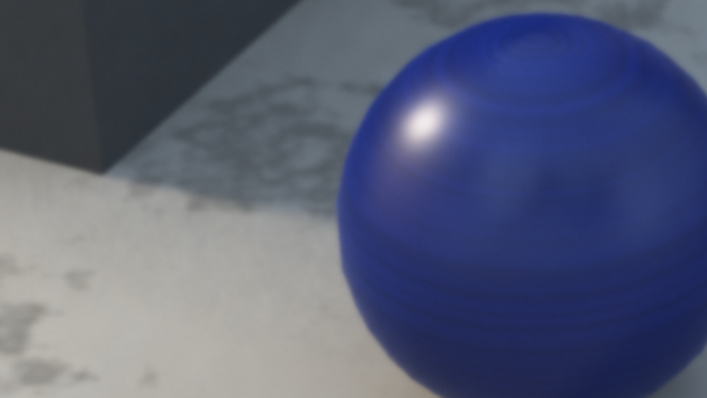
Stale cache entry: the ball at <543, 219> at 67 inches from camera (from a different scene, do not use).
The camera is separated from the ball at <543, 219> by 12.5 inches.
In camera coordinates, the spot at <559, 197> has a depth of 12.5 inches.
